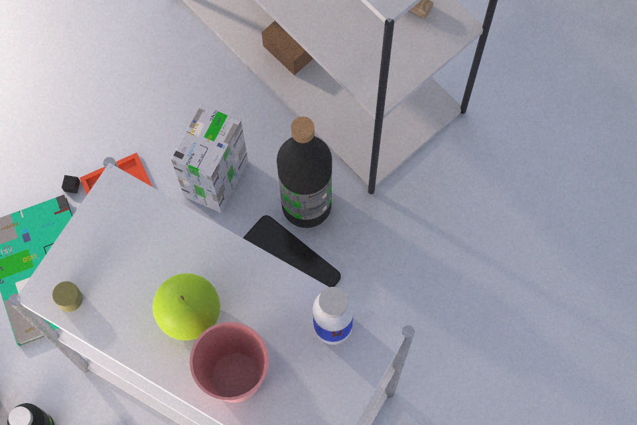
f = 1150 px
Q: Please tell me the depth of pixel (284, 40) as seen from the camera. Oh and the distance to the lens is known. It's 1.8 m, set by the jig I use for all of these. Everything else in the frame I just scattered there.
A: 1.8 m.
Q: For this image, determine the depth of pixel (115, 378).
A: 1.675 m.
